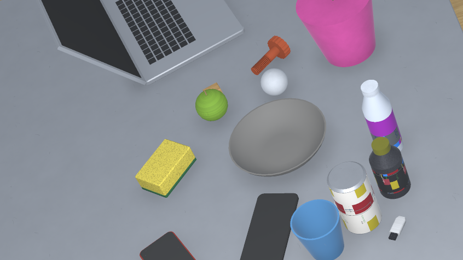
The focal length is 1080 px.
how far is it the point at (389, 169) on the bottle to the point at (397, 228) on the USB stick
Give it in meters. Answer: Roughly 0.1 metres in a straight line.
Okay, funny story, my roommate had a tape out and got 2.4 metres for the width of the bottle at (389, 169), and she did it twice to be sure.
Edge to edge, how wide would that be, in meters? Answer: I think there's been a mix-up: it looks like 0.05 metres, not 2.4 metres.
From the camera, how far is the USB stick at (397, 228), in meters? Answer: It's about 1.8 metres away.
